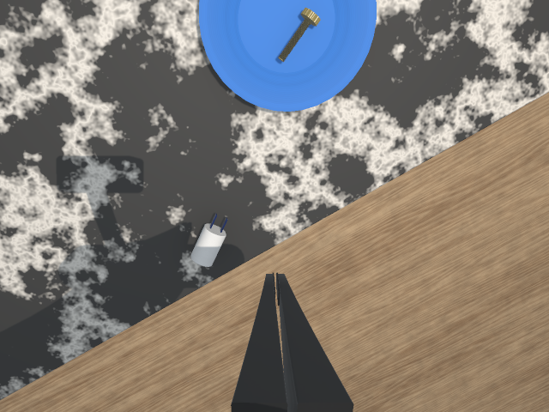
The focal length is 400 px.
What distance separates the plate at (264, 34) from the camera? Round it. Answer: Roughly 40 centimeters
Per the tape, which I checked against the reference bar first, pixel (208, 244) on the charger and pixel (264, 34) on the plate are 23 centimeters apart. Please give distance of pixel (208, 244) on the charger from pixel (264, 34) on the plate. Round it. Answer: 23 centimeters
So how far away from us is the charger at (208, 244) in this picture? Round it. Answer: Roughly 45 centimeters
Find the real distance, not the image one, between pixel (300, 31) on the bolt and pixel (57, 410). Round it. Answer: Roughly 185 centimeters
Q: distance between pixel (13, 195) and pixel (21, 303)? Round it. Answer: Roughly 14 centimeters
